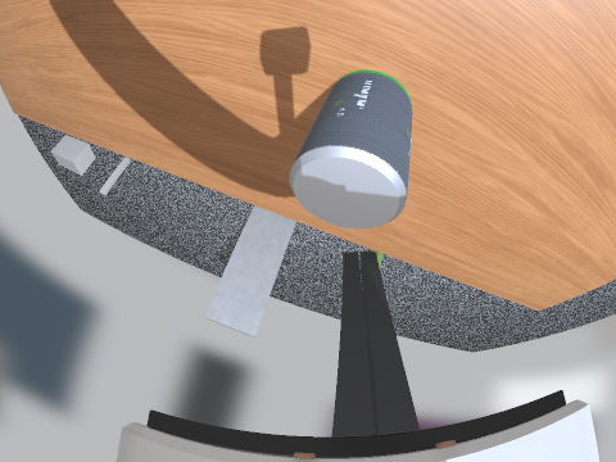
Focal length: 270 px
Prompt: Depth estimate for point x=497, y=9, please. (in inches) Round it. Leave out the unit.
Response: 4

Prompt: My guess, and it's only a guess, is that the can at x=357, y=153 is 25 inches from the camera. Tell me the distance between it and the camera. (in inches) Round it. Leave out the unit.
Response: 5

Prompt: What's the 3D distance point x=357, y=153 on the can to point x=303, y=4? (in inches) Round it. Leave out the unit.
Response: 5

